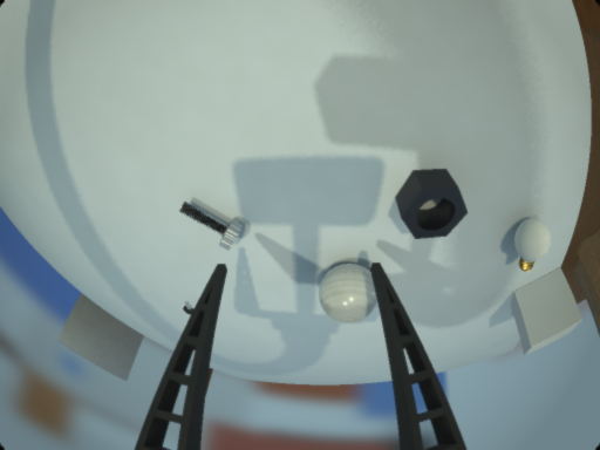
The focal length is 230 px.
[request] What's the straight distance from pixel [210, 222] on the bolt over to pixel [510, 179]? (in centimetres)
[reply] 18.2 cm
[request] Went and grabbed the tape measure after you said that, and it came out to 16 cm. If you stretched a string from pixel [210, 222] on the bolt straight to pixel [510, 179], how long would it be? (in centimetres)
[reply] 16 cm
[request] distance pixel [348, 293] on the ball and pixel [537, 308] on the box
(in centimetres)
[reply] 18.7 cm
